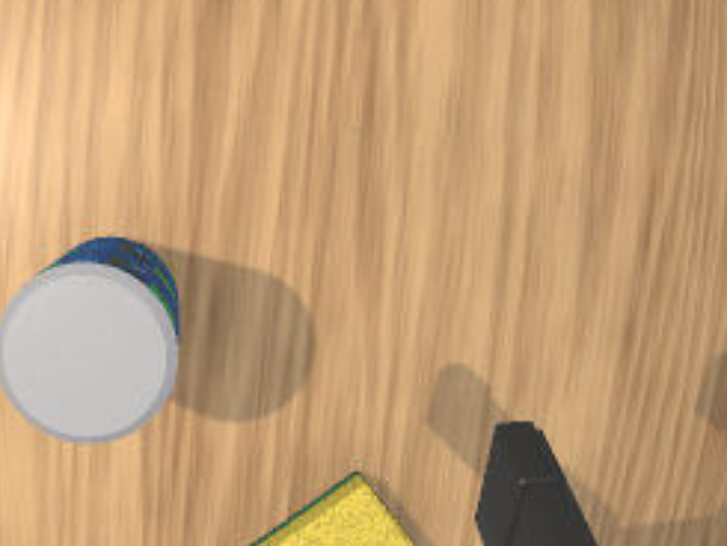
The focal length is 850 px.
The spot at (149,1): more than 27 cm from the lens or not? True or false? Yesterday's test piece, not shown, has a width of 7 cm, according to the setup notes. True
